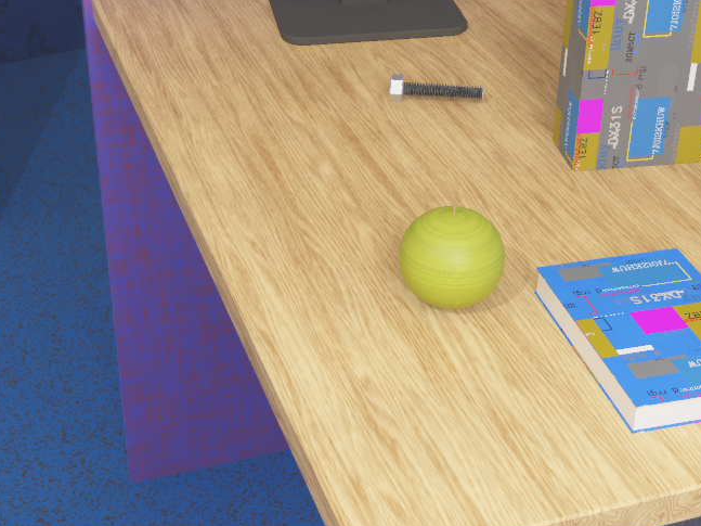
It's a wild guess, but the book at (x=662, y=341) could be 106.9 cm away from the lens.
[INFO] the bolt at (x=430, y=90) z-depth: 134 cm
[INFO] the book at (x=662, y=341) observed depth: 96.1 cm
